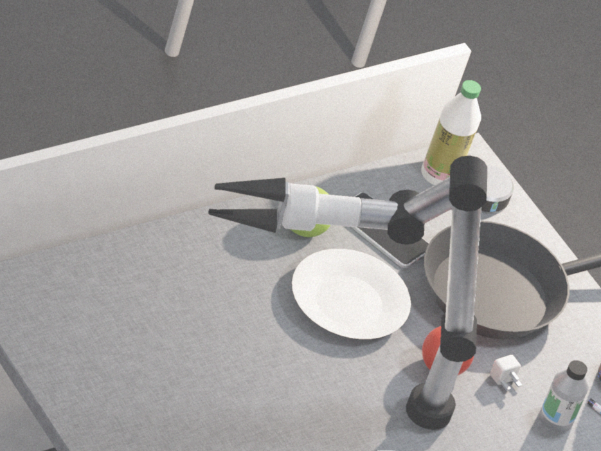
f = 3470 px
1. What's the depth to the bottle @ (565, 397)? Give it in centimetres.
531 cm
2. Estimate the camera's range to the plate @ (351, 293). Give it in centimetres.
546 cm
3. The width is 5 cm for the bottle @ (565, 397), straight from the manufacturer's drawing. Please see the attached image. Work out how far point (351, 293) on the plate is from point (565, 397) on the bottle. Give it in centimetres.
36 cm
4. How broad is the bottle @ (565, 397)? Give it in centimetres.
5 cm
